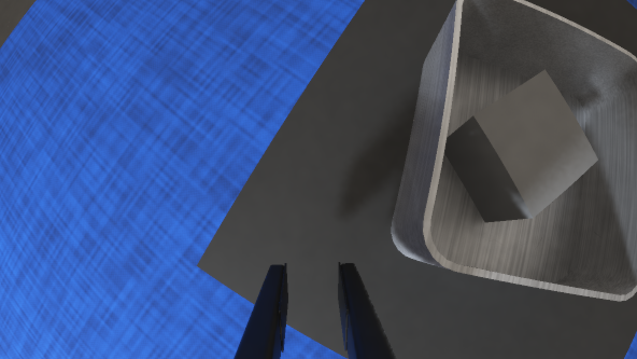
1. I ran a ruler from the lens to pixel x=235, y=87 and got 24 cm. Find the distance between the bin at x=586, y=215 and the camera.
20.4 cm
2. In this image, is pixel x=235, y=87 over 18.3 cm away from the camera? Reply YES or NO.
YES
